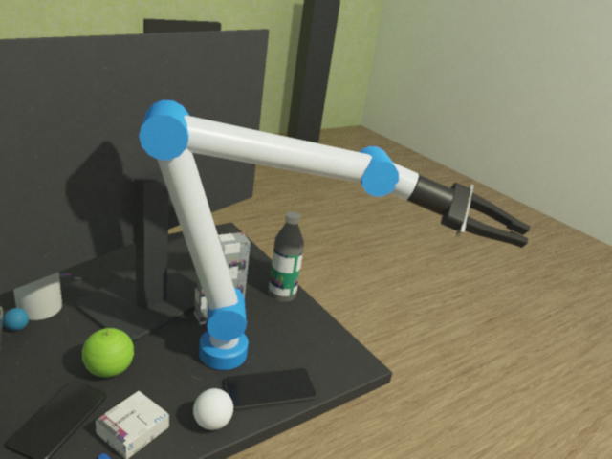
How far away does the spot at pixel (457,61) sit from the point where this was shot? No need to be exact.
~378 cm
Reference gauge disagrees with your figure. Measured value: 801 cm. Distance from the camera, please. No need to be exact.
801 cm
